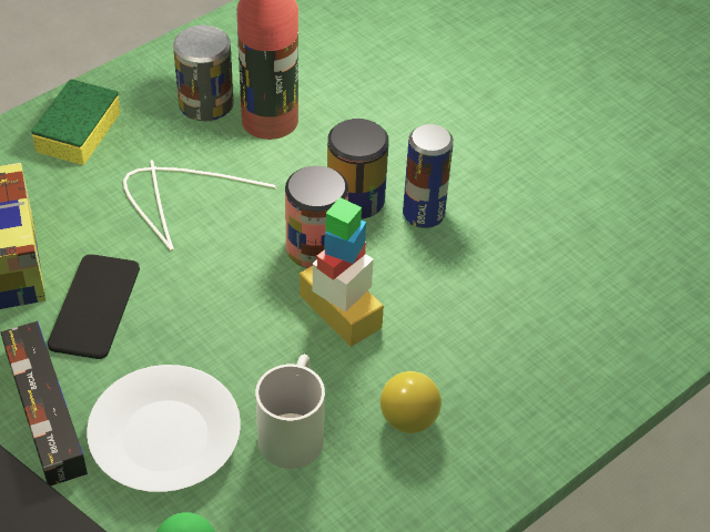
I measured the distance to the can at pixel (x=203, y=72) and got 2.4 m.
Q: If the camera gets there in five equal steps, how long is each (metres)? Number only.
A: 0.48
